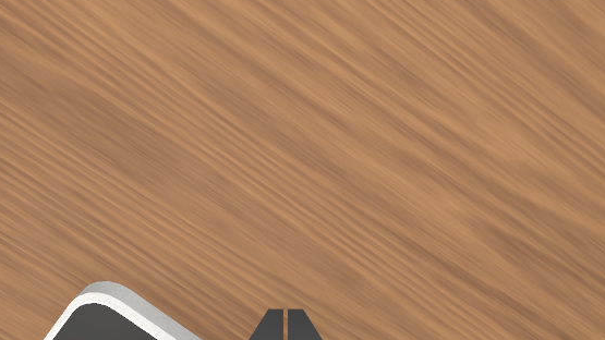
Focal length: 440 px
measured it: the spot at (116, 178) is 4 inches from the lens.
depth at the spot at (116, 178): 4 inches.
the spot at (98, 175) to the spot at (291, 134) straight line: 2 inches.
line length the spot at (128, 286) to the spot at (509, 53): 4 inches.
